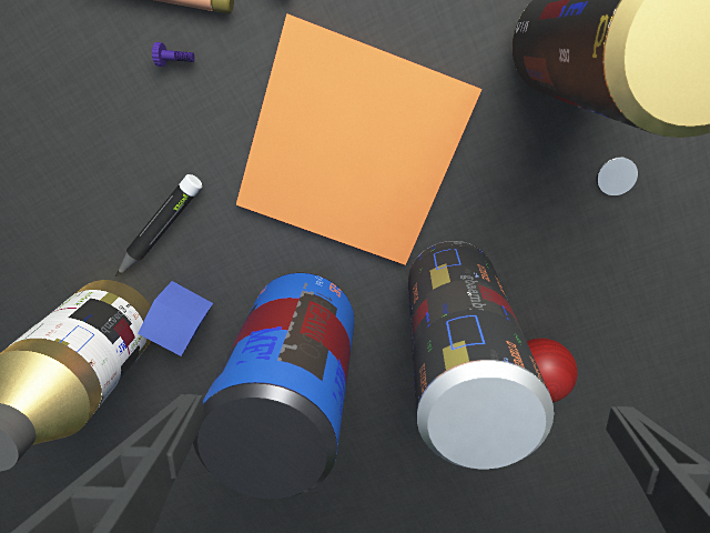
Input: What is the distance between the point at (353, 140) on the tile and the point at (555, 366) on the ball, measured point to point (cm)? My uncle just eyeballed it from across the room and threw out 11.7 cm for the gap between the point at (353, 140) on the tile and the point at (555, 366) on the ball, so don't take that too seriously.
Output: 17.5
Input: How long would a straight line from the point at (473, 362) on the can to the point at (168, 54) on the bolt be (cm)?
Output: 22
